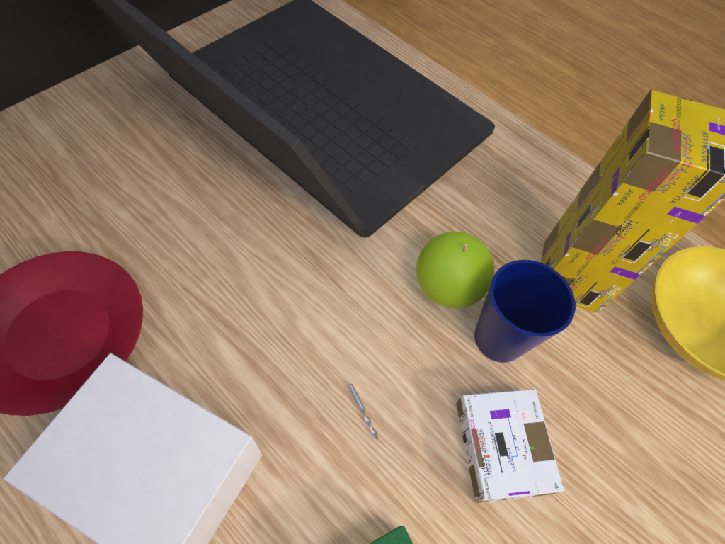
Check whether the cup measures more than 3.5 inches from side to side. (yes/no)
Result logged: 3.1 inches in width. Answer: no
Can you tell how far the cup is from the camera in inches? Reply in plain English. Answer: The z-distance from the camera to the cup is 15.5 inches.
